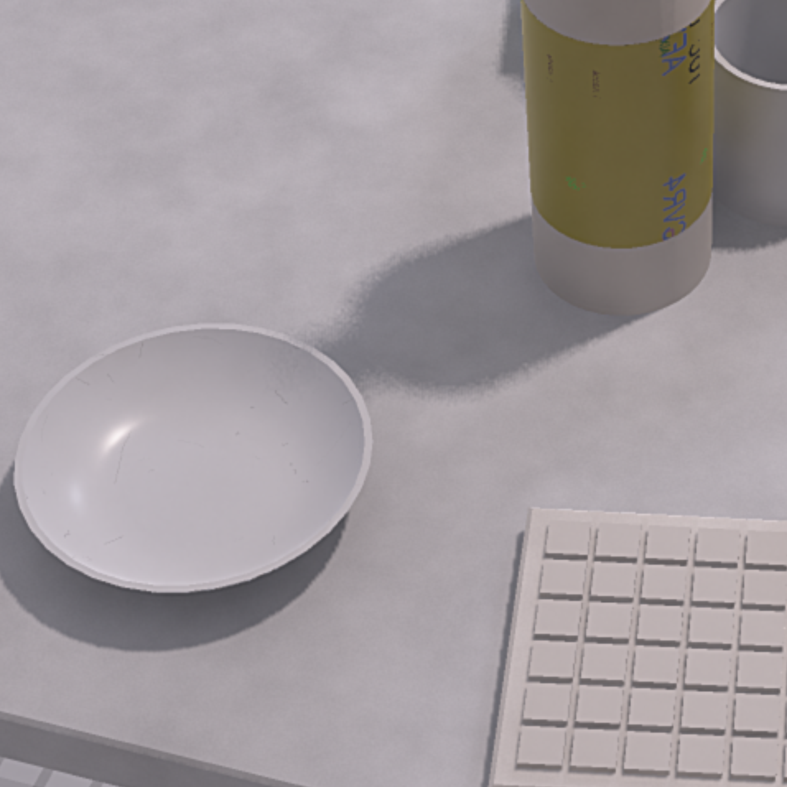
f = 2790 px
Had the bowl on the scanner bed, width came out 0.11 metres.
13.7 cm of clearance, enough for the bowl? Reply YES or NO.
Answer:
YES
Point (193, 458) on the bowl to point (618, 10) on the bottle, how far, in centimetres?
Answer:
The Euclidean distance from point (193, 458) on the bowl to point (618, 10) on the bottle measures 20.3 cm.
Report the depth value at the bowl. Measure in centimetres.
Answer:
The bowl is at a depth of 90.1 cm.
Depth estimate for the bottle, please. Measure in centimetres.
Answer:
In camera coordinates, the bottle has a depth of 86 cm.
